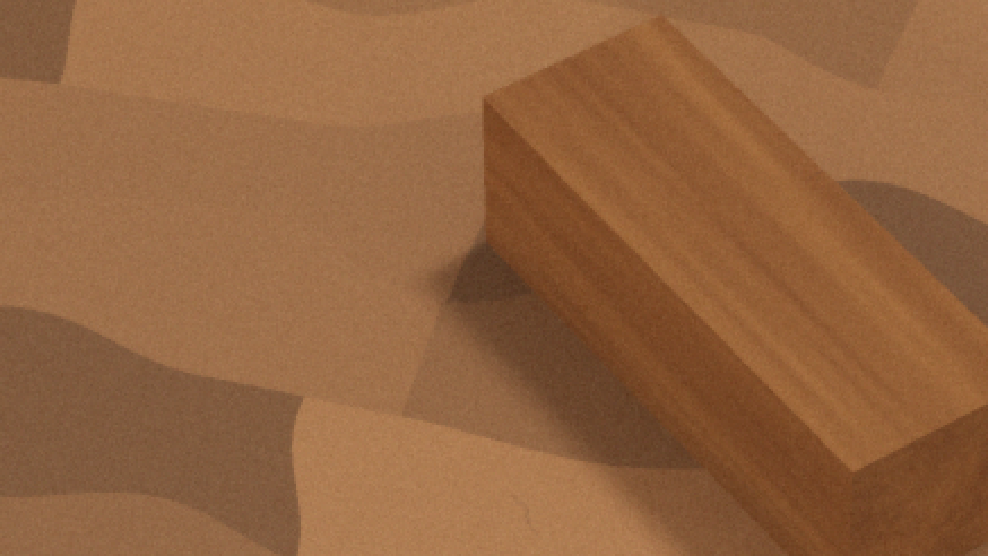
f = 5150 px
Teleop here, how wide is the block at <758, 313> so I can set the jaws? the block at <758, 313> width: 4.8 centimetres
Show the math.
Physical size ≈ 4.8 cm, as given
So the width is 4.8 cm.
